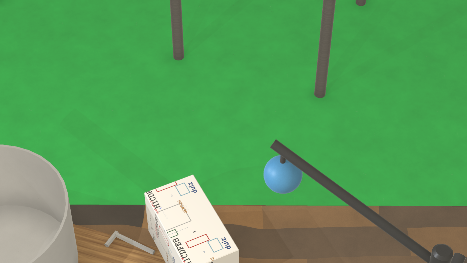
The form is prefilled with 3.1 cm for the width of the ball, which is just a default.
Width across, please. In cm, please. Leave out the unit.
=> 2.6
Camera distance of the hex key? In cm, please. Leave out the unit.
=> 111.9
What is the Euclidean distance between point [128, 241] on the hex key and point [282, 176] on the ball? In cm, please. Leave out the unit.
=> 55.8
